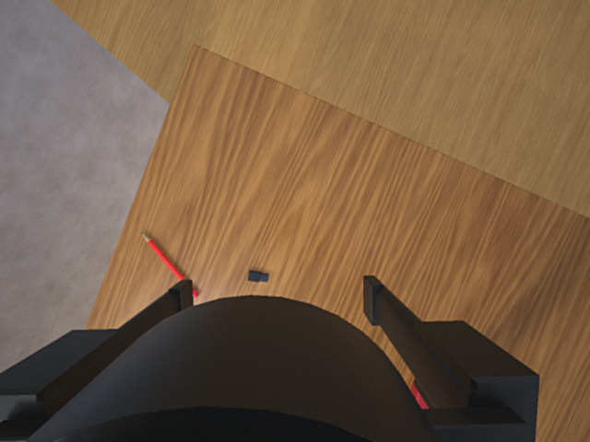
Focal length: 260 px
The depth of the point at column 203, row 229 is 37.4 centimeters.
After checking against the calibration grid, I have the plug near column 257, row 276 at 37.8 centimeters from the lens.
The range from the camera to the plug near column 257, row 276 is 37.8 centimeters.
